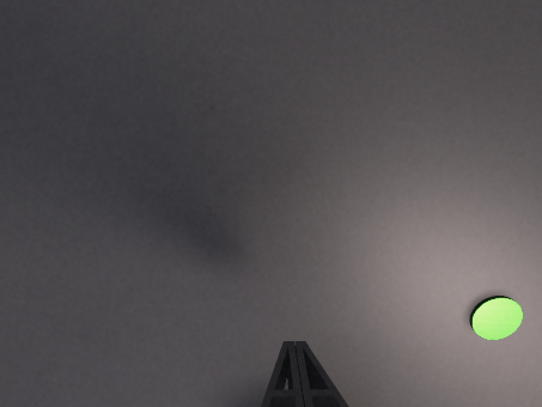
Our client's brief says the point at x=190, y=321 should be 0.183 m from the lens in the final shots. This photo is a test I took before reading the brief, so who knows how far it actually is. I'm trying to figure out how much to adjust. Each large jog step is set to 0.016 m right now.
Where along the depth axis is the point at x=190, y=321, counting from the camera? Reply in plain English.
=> About 0.155 m.
